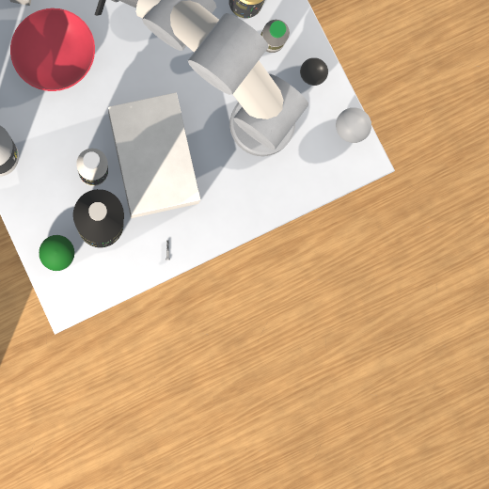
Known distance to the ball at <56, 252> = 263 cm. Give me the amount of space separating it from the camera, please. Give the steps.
Distance from the camera = 263.0 cm (given)
Answer: 263.0 cm
